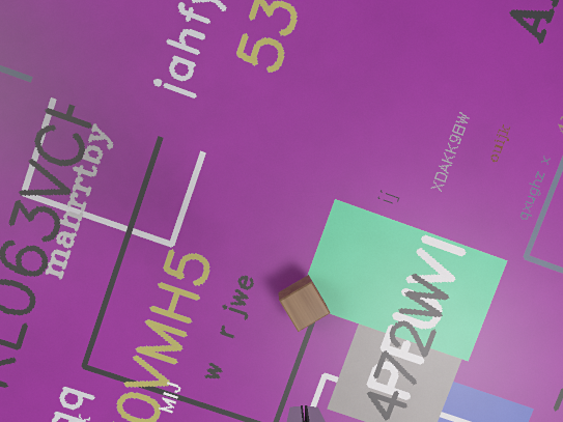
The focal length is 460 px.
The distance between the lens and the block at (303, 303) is 242 millimeters.
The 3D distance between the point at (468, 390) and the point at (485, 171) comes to 128 millimeters.
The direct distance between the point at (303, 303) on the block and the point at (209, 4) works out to 168 millimeters.
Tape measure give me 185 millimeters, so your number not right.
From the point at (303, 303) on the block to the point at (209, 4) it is 185 millimeters.
